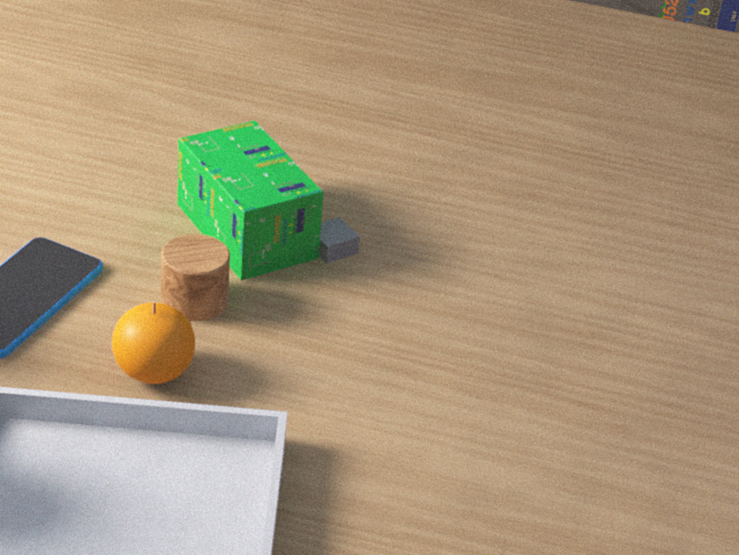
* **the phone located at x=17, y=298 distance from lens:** 132.8 cm.
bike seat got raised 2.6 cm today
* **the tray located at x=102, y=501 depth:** 116.6 cm.
